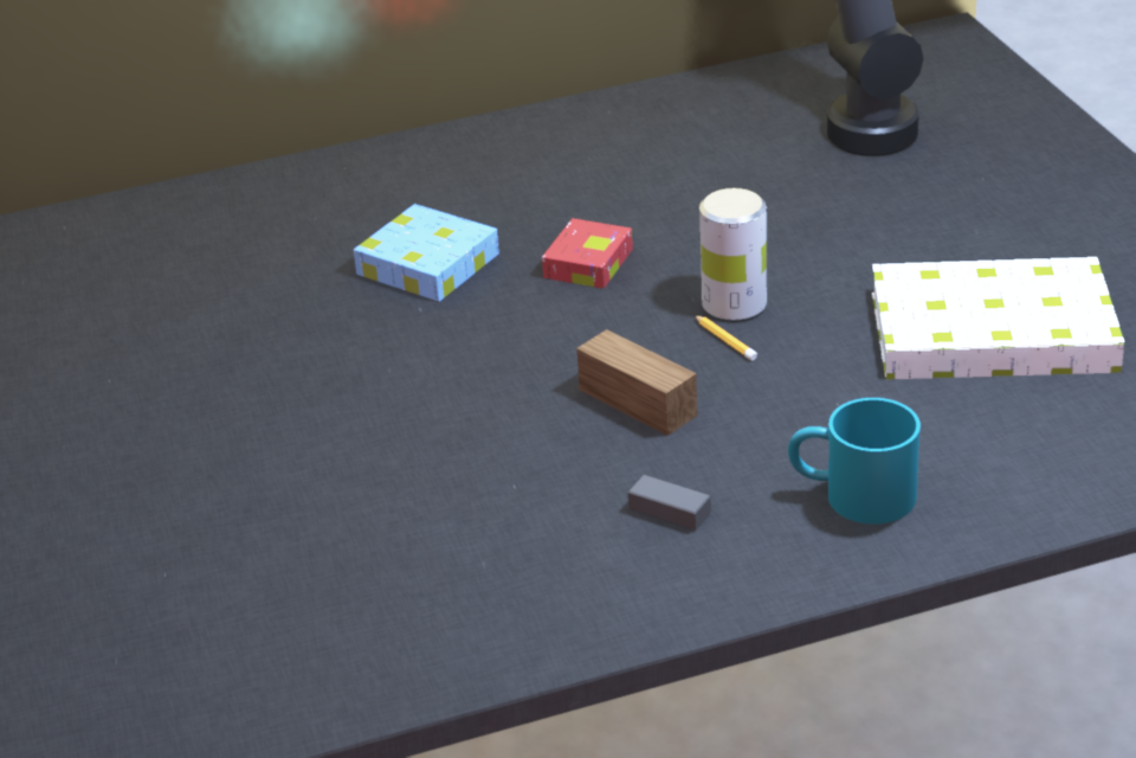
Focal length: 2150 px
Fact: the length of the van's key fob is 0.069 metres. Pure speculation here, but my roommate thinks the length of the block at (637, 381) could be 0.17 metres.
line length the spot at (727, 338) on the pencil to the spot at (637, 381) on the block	0.16 metres.
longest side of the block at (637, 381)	0.13 metres.
